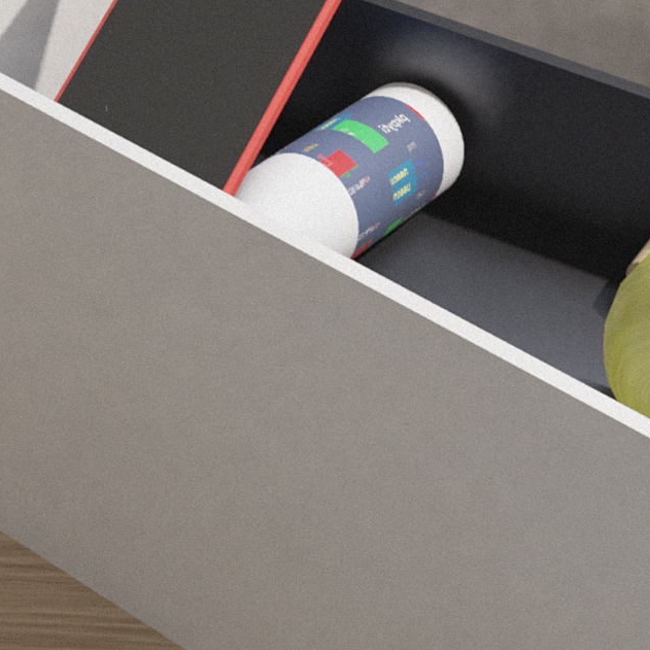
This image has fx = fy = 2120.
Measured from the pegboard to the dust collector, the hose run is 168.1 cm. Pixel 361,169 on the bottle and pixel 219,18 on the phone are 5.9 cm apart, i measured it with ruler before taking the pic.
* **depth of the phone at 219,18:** 50.7 cm.
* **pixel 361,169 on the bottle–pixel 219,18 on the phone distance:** 5.9 cm.
